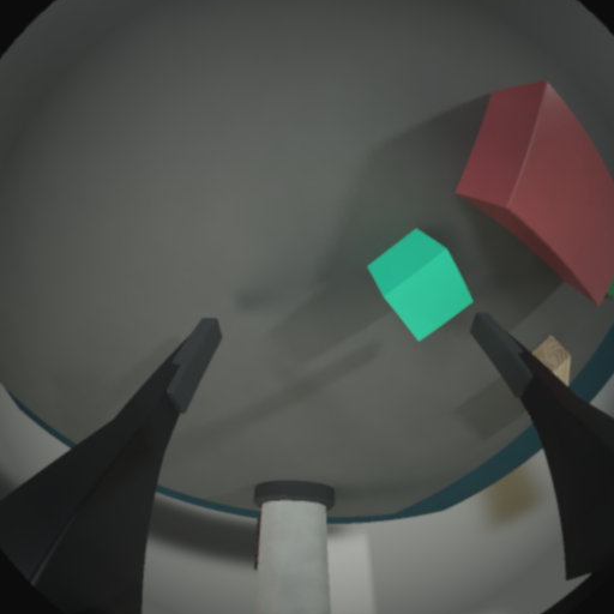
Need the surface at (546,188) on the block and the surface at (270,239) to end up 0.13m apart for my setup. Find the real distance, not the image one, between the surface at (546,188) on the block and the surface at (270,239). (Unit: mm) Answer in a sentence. Taking depth into account, the surface at (546,188) on the block and the surface at (270,239) are 95 mm apart.
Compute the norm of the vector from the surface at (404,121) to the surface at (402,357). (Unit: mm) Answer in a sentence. Taking depth into account, the surface at (404,121) and the surface at (402,357) are 103 mm apart.
